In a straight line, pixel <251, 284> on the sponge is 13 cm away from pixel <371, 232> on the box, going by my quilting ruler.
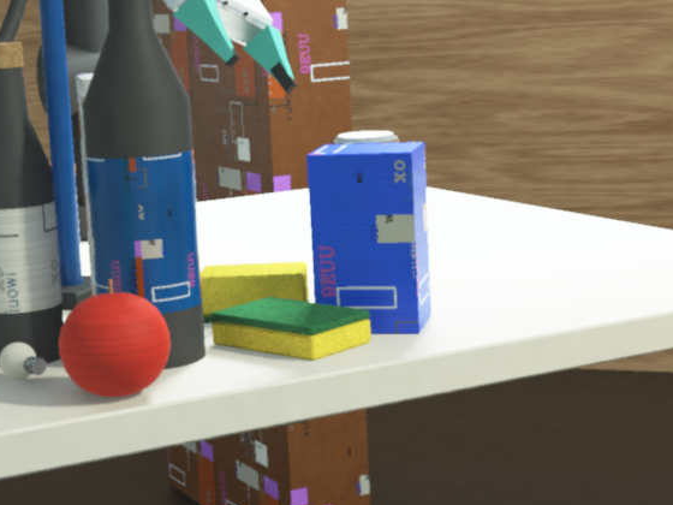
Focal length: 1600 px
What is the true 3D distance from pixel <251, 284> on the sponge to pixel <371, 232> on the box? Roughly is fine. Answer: 13 cm.
